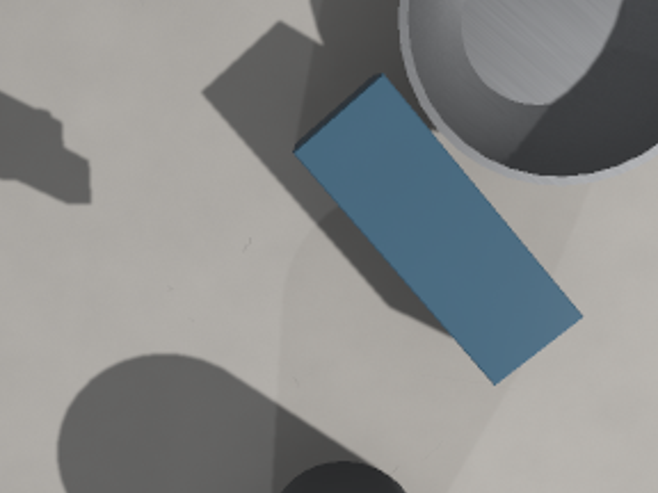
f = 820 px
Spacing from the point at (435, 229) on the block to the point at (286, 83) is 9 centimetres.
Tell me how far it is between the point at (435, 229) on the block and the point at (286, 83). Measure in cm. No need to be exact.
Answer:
9 centimetres
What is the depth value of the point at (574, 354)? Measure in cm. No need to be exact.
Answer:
~36 centimetres
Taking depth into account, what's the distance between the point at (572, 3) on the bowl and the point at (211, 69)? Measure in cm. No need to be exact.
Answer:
~15 centimetres
